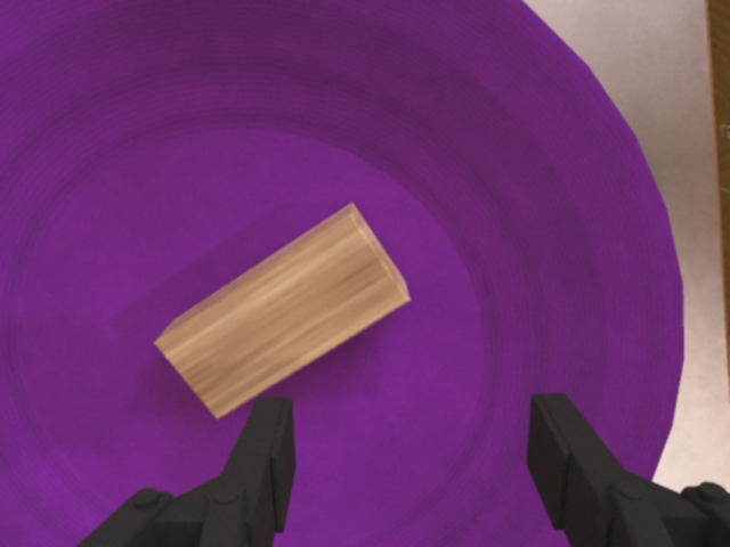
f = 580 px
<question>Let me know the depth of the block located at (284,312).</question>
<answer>about 0.166 m</answer>
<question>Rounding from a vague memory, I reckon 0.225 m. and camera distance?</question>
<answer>about 0.166 m</answer>
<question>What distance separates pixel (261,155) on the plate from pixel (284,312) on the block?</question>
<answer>about 0.048 m</answer>
